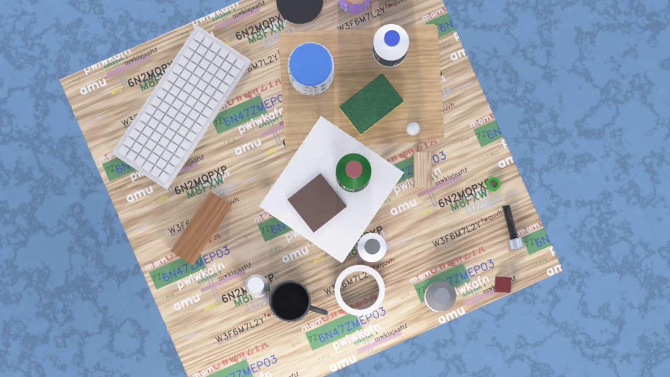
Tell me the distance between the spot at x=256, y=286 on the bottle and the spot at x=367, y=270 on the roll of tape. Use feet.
0.7 feet
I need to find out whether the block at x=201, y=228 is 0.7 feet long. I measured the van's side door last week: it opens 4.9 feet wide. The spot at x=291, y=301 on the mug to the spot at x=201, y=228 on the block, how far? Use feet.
0.7 feet
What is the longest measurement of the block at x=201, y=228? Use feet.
0.4 feet
